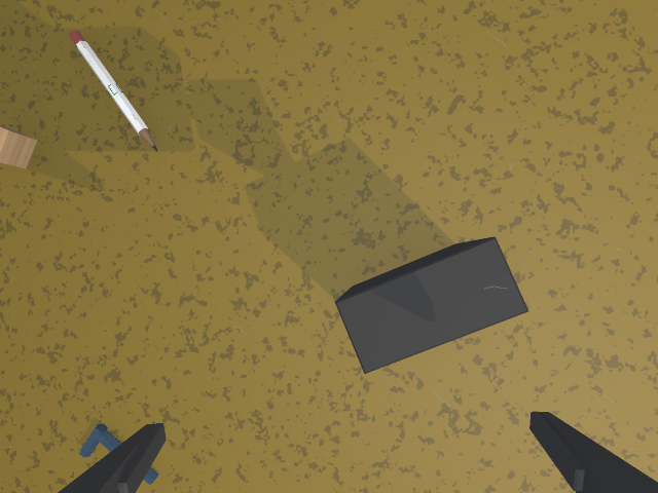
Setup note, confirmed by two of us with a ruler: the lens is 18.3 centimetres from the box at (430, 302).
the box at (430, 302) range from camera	18.3 centimetres
